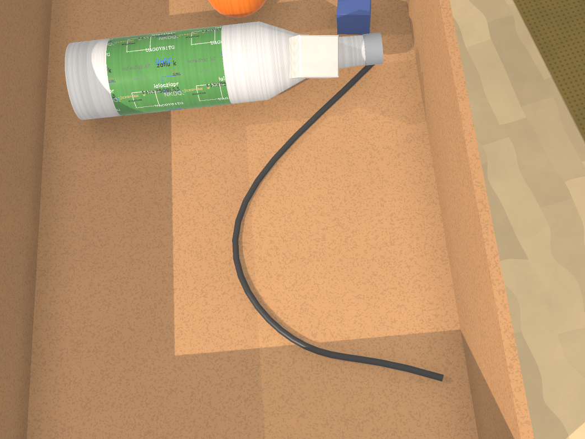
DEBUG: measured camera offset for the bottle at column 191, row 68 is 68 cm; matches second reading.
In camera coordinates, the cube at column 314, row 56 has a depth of 66.1 cm.
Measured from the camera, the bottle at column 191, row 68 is 68 cm away.
